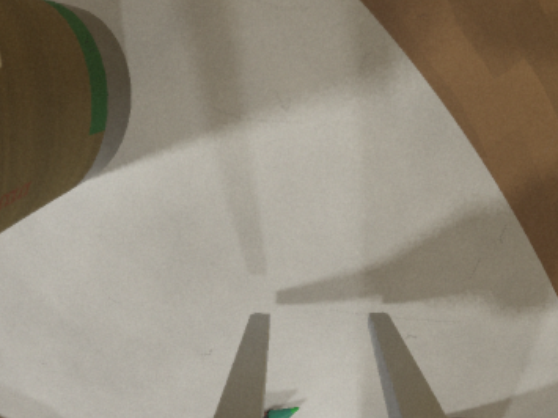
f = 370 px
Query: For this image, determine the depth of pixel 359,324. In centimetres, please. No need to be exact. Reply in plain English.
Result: Estimated at 12 cm.
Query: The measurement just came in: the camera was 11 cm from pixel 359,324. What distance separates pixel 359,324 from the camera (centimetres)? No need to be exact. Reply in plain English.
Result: 11 cm.
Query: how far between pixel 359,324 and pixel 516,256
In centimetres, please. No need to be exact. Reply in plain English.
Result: 5 cm
